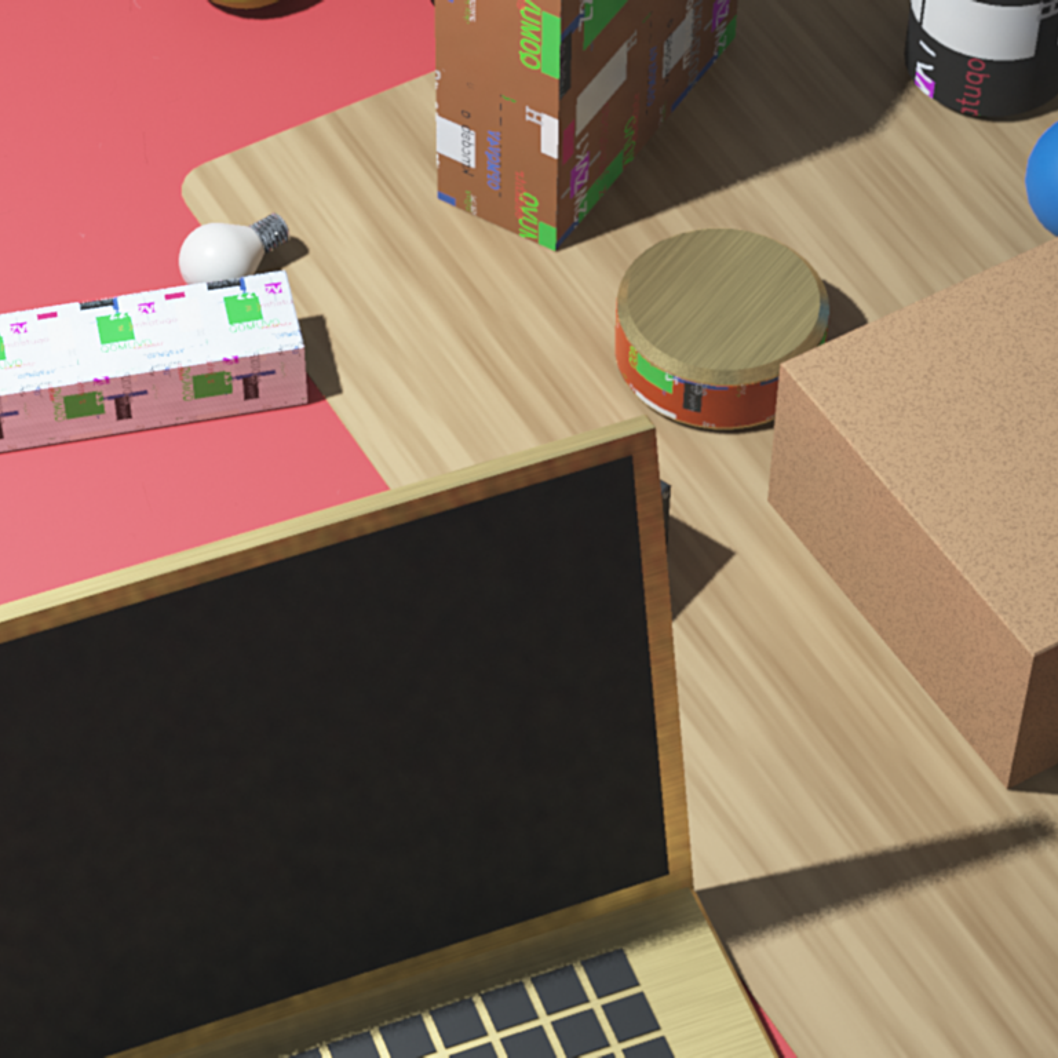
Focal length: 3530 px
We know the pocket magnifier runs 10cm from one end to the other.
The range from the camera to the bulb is 144cm.
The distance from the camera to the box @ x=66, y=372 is 140cm.
